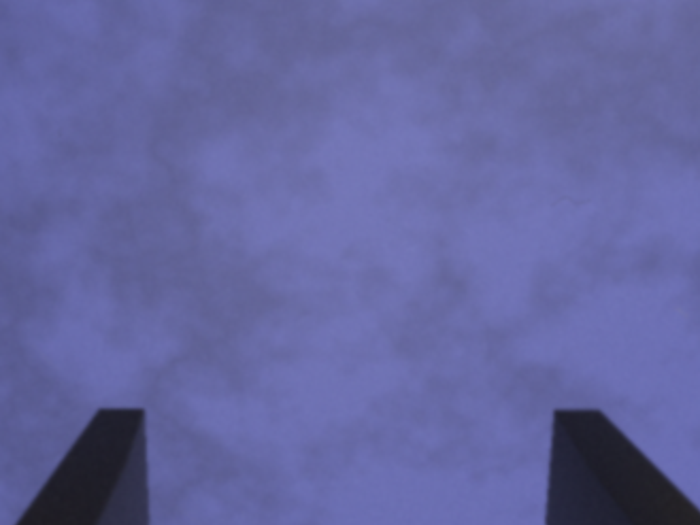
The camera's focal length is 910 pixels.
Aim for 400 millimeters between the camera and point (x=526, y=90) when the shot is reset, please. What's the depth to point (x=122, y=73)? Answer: 282 millimeters
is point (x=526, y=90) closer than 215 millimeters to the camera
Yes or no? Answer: no
